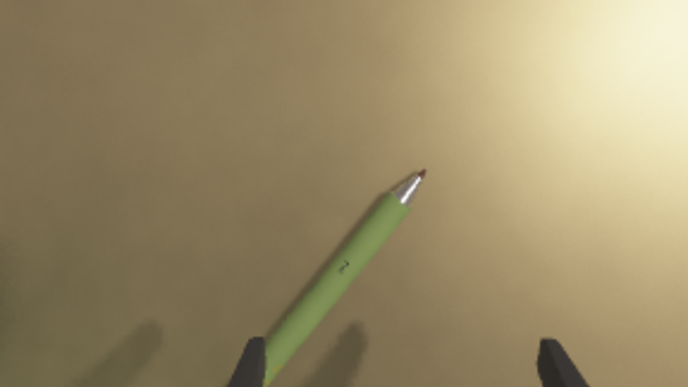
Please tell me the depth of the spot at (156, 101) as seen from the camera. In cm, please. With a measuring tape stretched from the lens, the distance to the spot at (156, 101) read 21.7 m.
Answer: About 21.7 cm, going by the photo. Is 21.7 m a typo?
